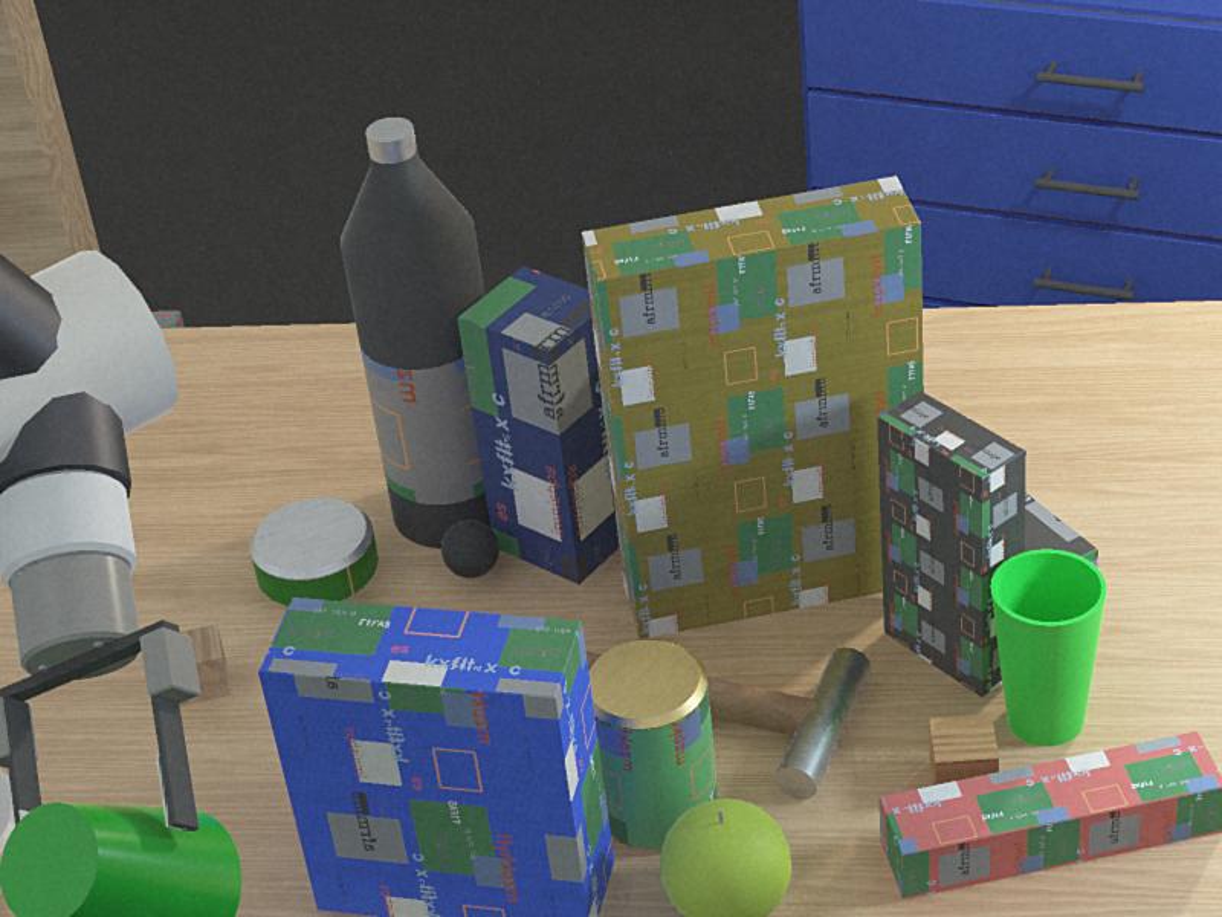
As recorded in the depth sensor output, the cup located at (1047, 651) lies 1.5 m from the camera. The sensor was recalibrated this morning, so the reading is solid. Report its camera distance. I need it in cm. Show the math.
Depth: about 150.0 cm, as given
So the depth is 150.0 cm.
